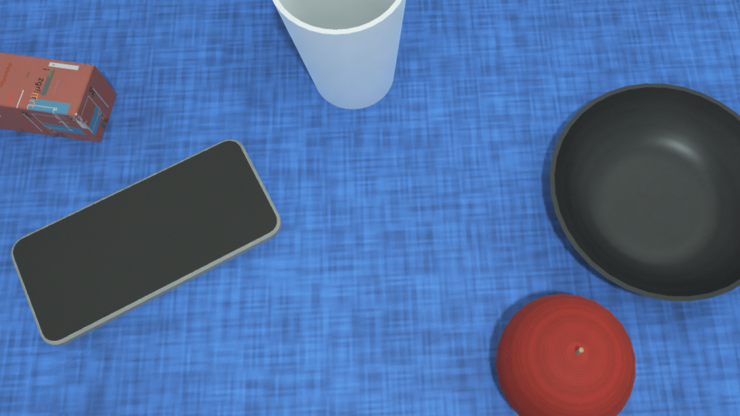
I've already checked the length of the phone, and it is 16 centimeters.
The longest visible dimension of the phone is 16 centimeters.
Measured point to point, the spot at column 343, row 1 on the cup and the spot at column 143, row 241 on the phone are 20.5 centimeters apart.
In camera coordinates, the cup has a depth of 50.7 centimeters.
